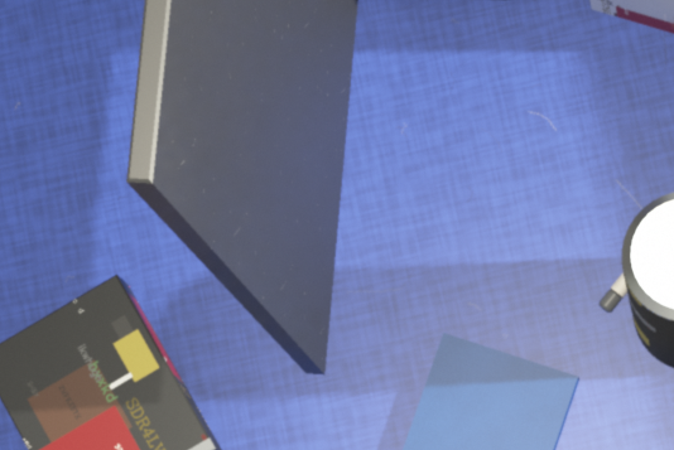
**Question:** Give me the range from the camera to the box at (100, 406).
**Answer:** 1.285m

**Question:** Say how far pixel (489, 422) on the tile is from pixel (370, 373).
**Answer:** 0.059m

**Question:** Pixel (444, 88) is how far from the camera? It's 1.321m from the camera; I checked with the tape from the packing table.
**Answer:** 1.321m

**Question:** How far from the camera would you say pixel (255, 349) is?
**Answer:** 1.308m

